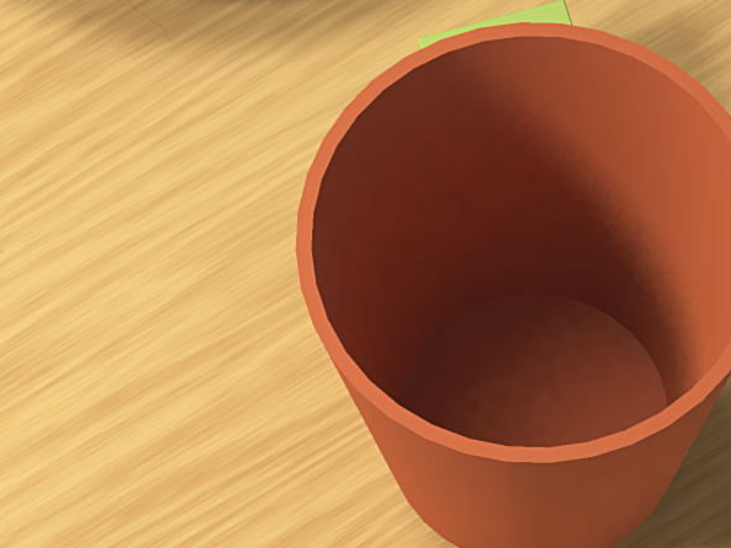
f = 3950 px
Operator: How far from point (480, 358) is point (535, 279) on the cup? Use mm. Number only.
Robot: 21
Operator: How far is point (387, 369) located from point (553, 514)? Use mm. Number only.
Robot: 66
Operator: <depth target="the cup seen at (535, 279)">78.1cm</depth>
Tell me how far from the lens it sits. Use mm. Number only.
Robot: 781
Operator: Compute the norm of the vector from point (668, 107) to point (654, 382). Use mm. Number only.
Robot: 86
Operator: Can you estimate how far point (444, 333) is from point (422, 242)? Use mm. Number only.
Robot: 35
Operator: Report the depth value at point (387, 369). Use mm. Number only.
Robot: 765
